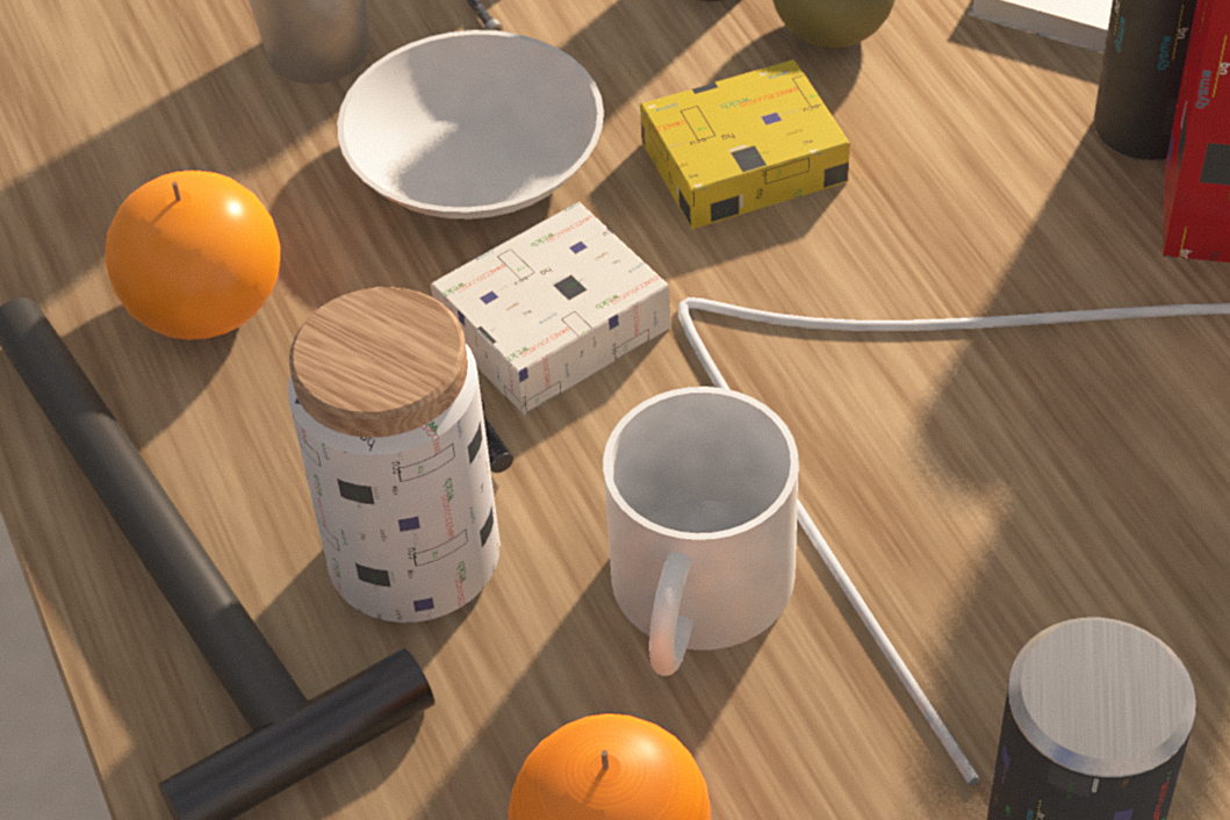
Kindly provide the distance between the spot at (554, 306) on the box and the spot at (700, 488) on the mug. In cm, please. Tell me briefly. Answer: roughly 11.6 centimeters
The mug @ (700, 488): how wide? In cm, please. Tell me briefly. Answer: Around 7.6 centimeters, I'd say.
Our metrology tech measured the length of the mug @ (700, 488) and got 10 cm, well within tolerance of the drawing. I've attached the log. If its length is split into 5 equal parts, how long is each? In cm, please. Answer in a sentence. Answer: That comes to 2 centimeters.
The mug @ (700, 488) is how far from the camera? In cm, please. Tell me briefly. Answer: 91.3 centimeters.
